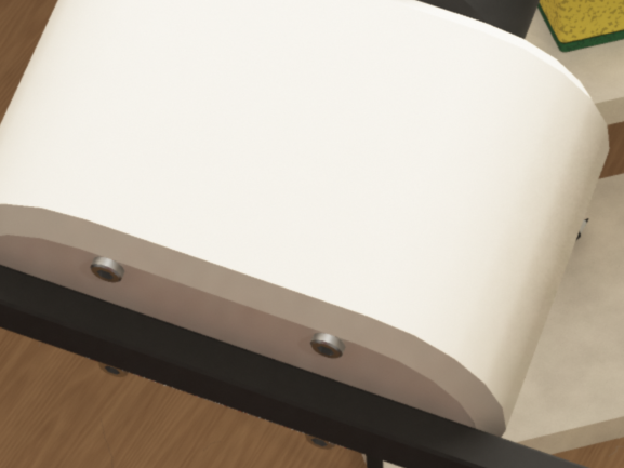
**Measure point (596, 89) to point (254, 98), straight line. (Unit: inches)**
52.1 inches

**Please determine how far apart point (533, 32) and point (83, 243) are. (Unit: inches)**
54 inches

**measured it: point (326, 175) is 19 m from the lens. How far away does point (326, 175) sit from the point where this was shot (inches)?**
I think there's been a mix-up: it looks like 19 inches, not 19 m.

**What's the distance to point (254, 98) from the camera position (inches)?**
19.2 inches

